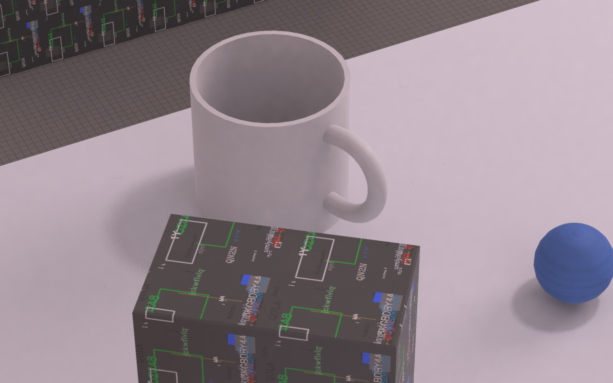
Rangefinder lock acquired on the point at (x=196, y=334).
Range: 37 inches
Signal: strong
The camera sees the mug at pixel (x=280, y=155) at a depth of 49 inches.
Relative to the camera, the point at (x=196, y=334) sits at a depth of 37 inches.
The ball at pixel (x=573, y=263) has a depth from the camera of 48 inches.
